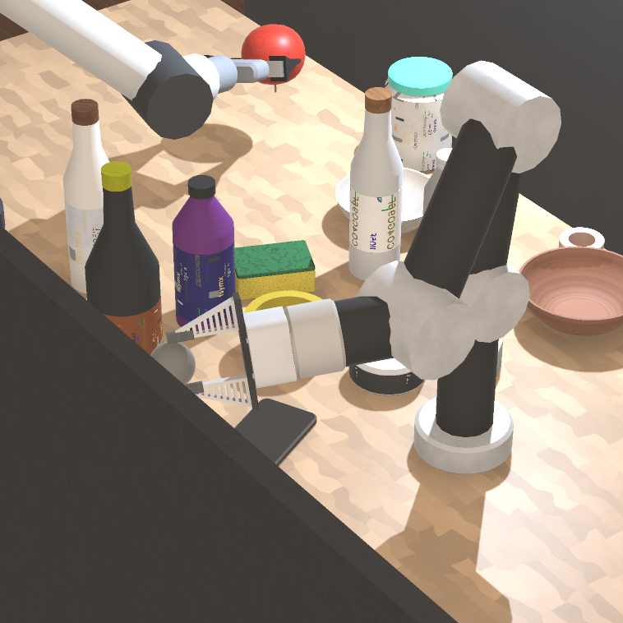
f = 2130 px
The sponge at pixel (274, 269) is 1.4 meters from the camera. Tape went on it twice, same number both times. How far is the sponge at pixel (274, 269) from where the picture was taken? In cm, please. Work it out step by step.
Distance = 140.0 cm, as given
No estimate is needed, so the answer is 140.0 cm.
